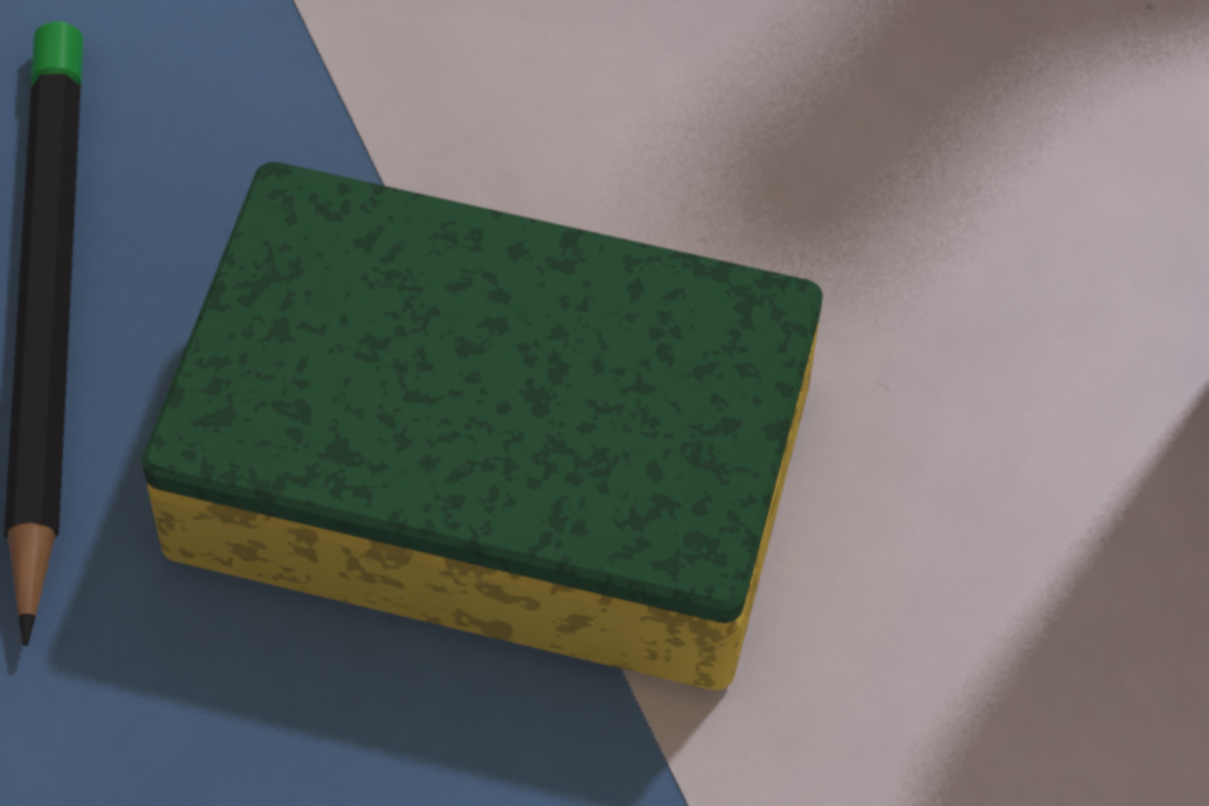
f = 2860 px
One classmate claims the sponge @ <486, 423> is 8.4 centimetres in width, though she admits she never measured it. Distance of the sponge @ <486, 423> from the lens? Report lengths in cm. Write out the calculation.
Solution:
Actual span ≈ 6.2 cm
Endpoints: (427, 622), (524, 216)
Apparent span = sqrt((524 - 427)^2 + (622 - 216)^2) = 417 px
Depth = focal length * actual span / apparent span = 2860 * 6.2 / 417 = 42.5 cm
